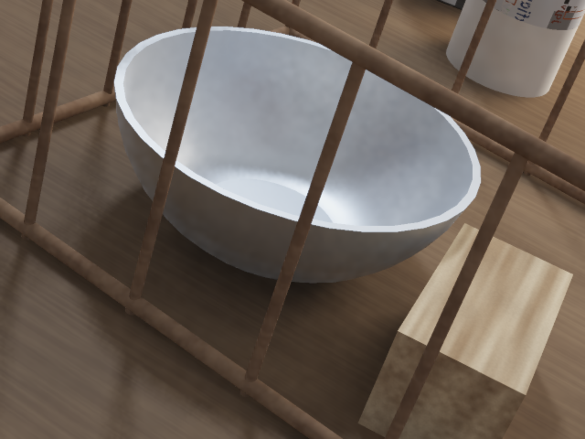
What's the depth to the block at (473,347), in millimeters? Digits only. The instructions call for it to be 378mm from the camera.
326

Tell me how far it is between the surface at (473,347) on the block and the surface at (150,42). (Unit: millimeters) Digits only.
167

